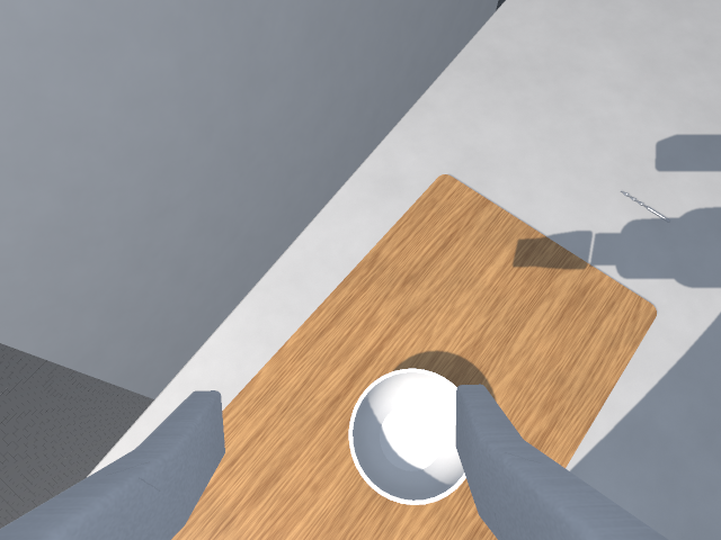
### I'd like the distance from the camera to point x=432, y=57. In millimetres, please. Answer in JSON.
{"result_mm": 1305}

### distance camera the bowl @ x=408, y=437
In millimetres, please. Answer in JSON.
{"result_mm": 376}

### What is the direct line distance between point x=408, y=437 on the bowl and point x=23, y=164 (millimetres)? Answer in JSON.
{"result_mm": 509}

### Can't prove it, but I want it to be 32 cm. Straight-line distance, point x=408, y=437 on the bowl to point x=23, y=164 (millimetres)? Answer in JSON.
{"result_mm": 509}

